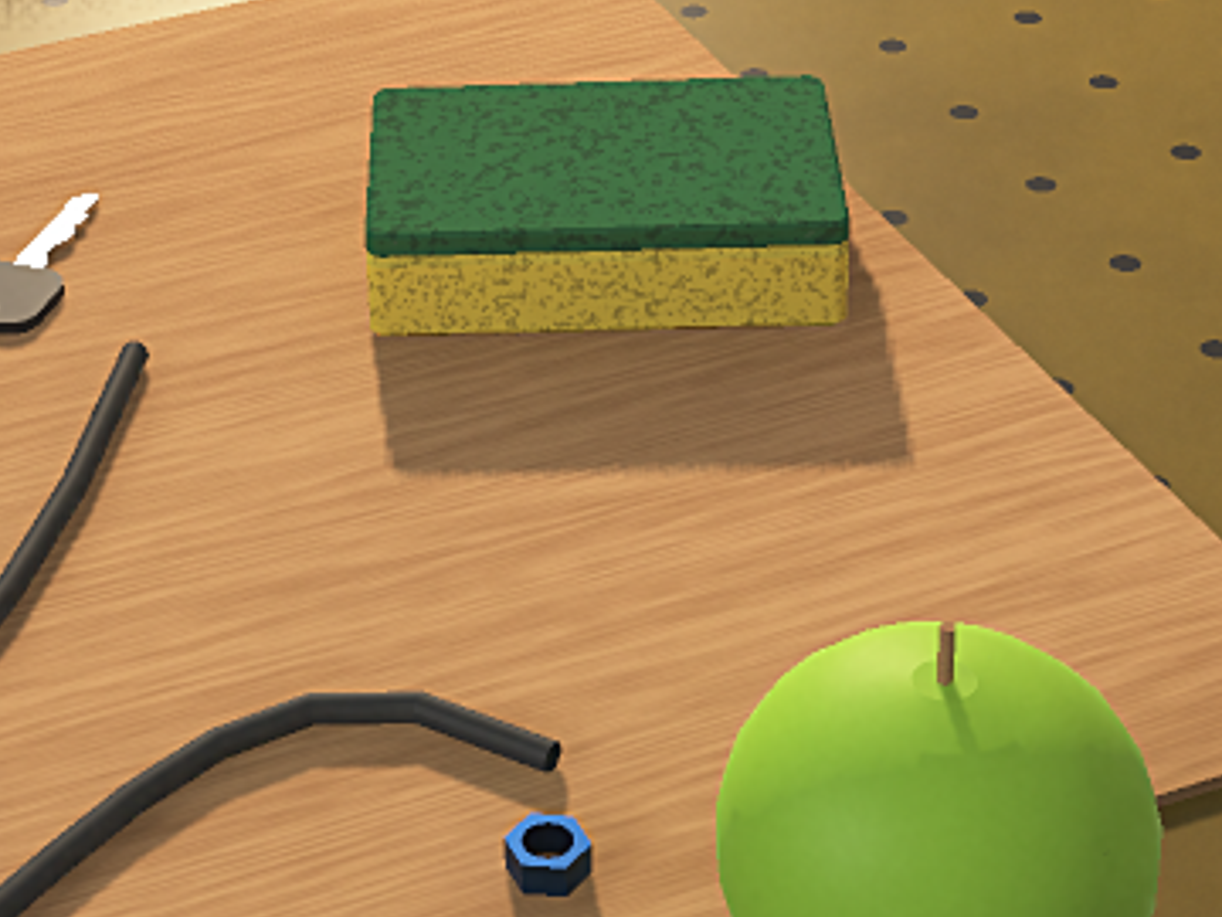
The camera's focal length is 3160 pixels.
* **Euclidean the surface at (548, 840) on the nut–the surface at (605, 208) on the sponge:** 17 cm
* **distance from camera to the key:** 70 cm
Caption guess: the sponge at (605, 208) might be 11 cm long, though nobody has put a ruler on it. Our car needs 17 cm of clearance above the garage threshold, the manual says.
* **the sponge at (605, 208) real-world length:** 10 cm
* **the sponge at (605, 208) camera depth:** 67 cm
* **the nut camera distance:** 54 cm
